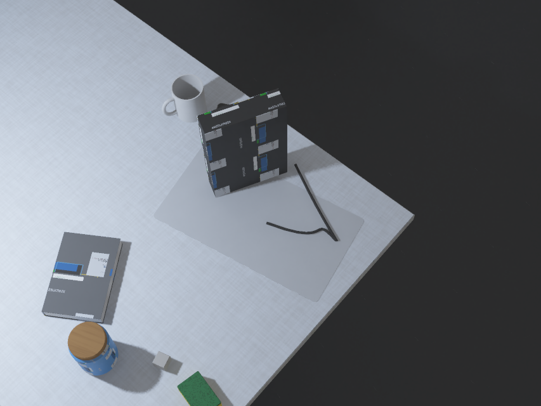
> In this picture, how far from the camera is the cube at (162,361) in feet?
Roughly 5.7 feet.
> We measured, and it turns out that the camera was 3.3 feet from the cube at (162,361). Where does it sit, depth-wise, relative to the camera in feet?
3.3 feet.
